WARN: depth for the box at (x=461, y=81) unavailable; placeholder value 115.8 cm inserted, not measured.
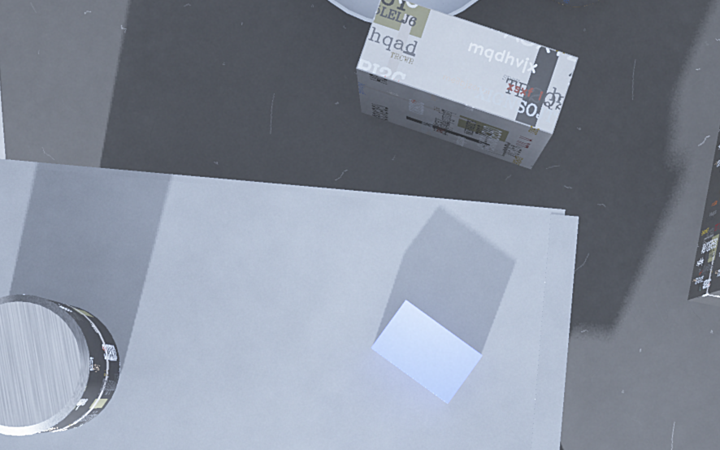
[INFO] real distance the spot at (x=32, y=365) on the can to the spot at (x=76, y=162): 60.5 cm
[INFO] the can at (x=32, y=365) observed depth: 91.5 cm
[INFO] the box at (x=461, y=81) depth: 129.3 cm
